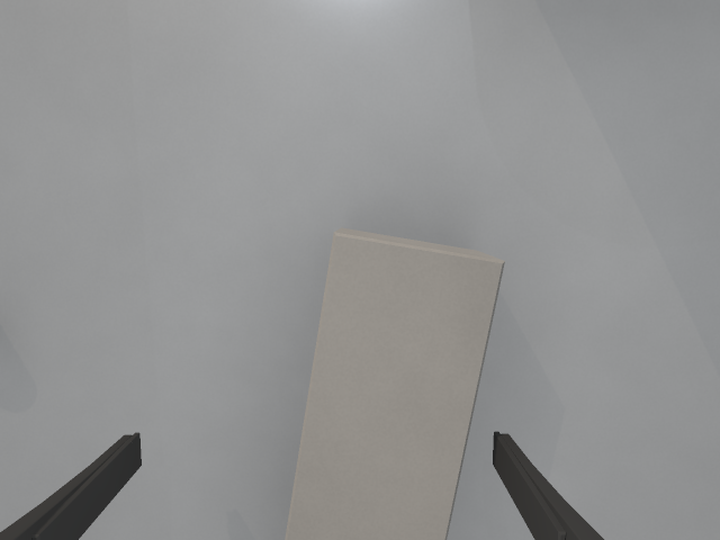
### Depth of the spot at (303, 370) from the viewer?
0.148 meters.

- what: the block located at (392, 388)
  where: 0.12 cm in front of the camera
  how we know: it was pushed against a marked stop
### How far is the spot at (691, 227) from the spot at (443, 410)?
0.095 meters.

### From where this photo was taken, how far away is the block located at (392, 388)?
It looks closer to 0.117 meters, so I'd double-check that 0.12 cm.

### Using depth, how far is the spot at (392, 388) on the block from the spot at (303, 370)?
0.041 meters.

